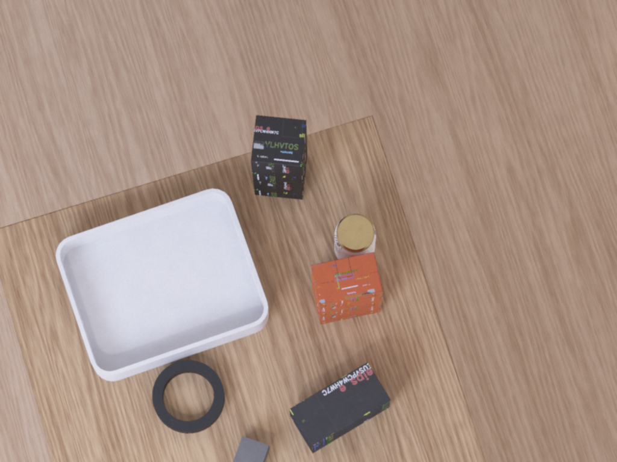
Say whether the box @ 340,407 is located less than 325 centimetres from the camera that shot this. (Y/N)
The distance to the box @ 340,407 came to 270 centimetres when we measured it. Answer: Y
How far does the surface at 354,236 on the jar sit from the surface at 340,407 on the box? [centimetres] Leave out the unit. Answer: 19
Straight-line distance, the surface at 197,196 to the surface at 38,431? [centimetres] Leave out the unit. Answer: 68
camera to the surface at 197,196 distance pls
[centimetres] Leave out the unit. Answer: 277
